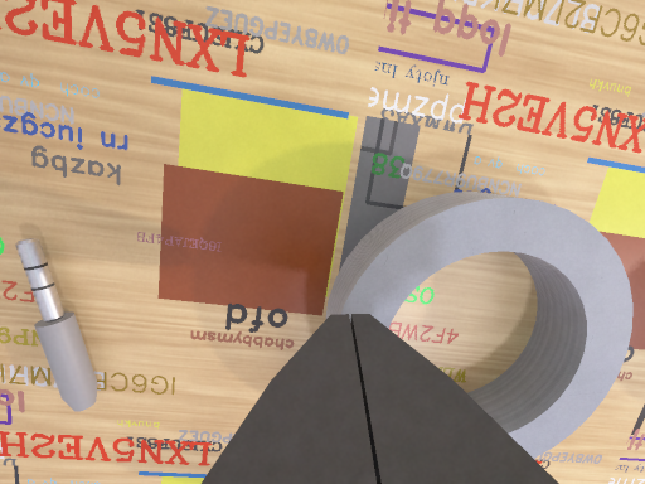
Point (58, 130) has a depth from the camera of 105 mm.
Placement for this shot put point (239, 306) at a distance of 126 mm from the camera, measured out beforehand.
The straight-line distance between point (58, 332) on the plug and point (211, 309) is 51 mm.
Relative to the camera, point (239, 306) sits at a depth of 126 mm.
